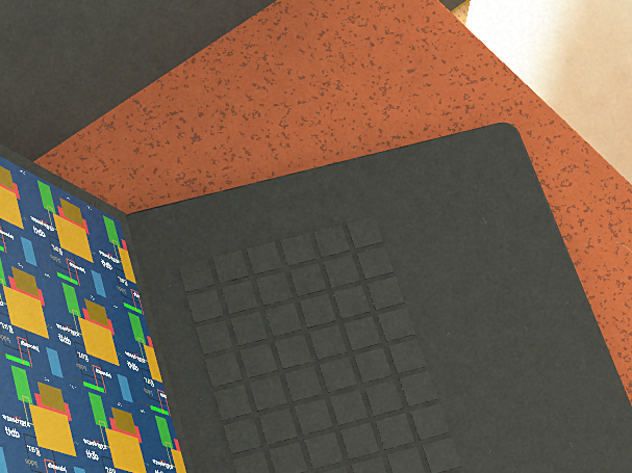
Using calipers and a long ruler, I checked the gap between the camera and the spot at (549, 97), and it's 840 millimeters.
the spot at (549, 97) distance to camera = 840 millimeters
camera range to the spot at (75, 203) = 564 millimeters
